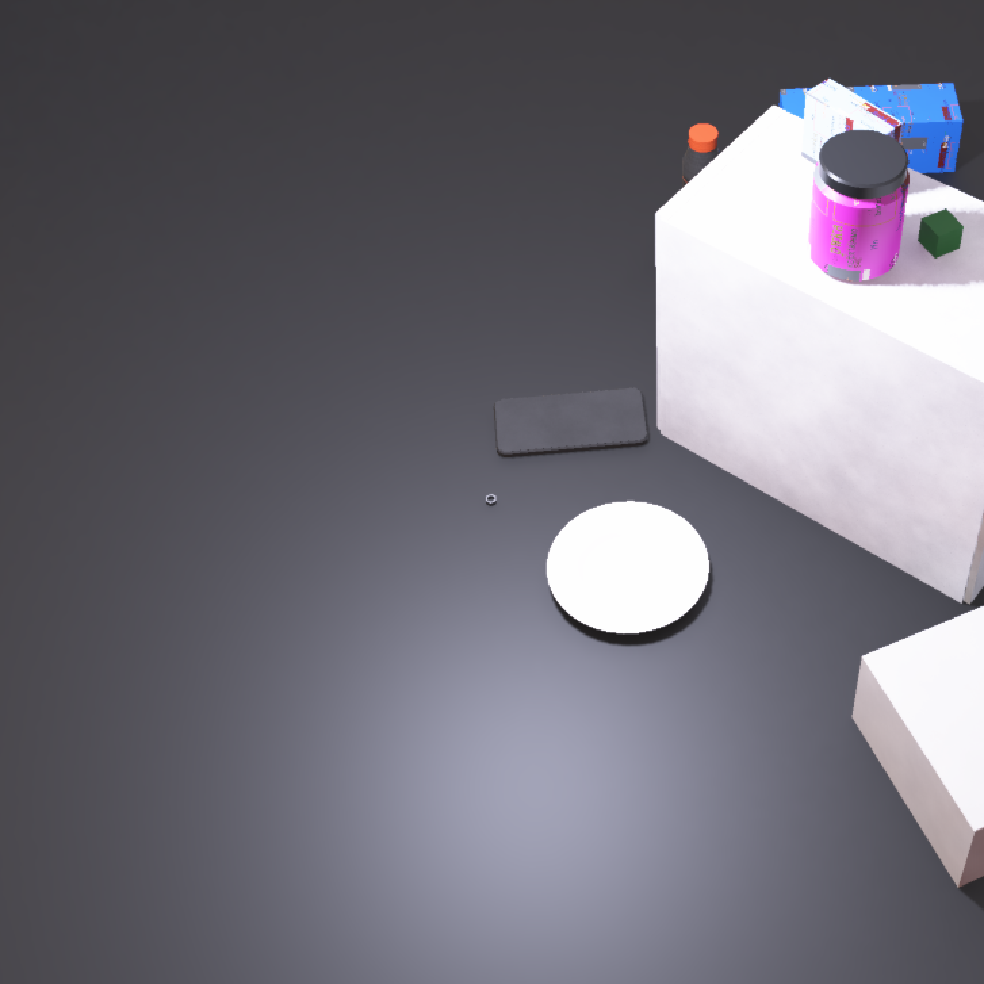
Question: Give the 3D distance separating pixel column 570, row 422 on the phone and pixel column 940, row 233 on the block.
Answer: Close to 0.44 m.

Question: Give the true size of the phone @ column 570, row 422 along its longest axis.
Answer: Looks like 0.15 m.

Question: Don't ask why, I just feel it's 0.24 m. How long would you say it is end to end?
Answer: I'd say 0.15 m.

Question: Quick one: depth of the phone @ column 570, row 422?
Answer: I'd estimate 1.64 m.

